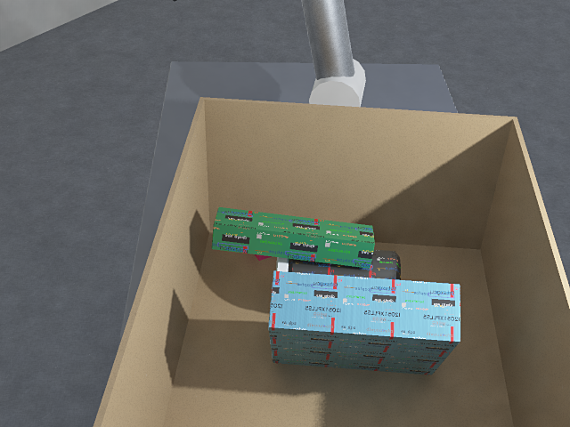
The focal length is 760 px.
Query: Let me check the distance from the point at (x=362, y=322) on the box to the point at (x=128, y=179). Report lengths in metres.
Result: 1.874
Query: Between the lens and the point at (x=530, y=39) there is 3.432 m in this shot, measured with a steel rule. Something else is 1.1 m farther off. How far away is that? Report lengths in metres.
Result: 4.532
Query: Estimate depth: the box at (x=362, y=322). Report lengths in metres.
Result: 0.759
